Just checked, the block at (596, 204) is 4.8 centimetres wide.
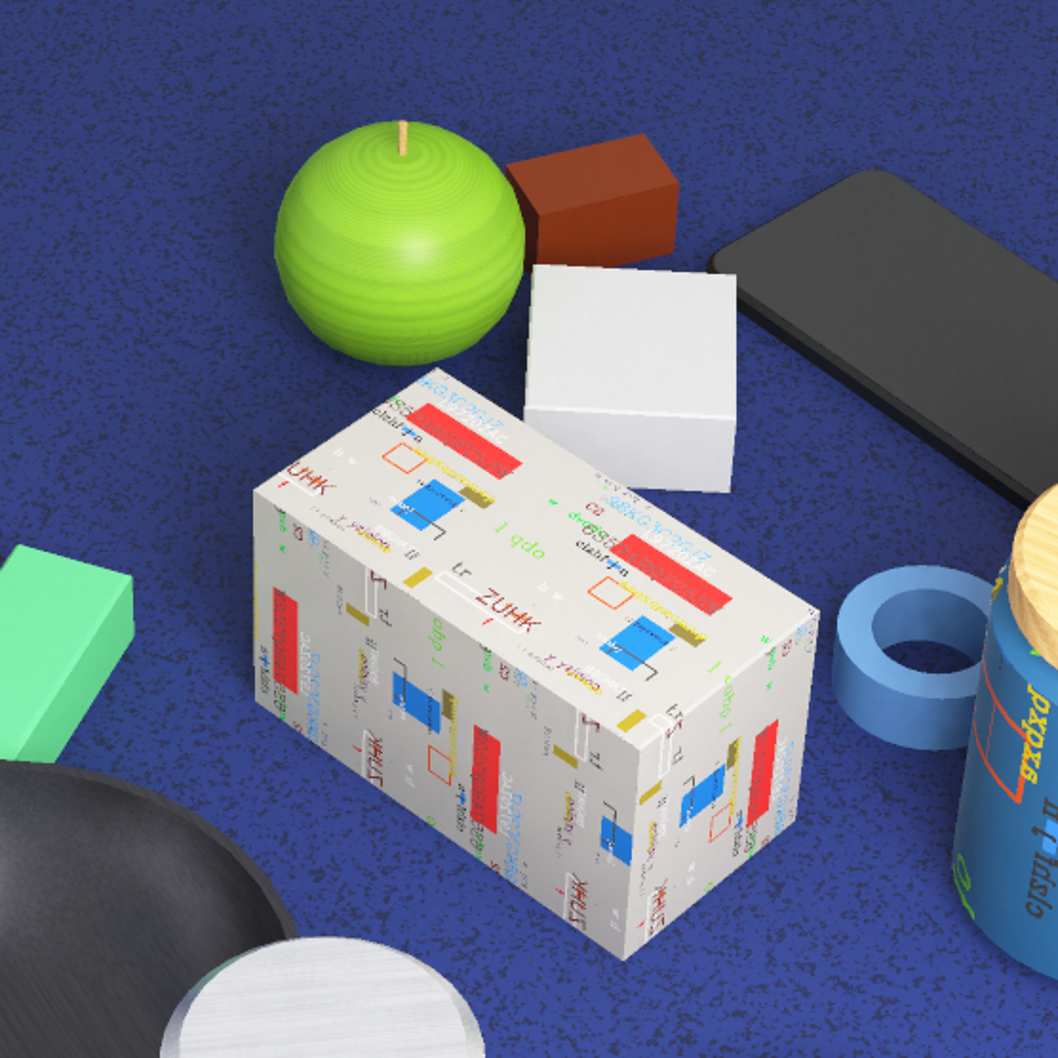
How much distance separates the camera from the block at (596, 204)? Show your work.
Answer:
True size = 4.8 cm (your figure)
Endpoints: (524, 223), (678, 188)
Size in the image = √((678 − 524)² + (223 − 188)²) = 158 px
Focal length ≈ 4170 px
Depth = focal length × true size ÷ size in the image = 4170 × 4.8 ÷ 158 = 126.7 cm
